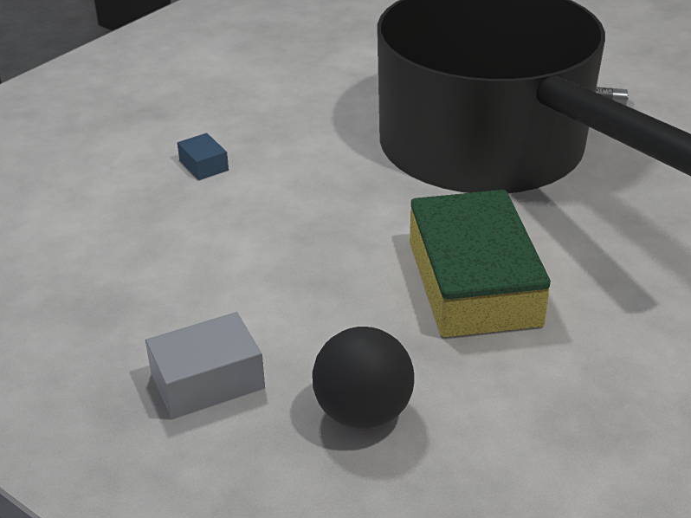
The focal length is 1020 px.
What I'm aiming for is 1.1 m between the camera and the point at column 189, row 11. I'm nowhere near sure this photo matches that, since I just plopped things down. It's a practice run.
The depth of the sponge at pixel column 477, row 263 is 0.63 m.
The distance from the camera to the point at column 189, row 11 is 1.02 m.
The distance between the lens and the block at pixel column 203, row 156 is 0.77 m.
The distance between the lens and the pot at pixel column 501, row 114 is 0.71 m.
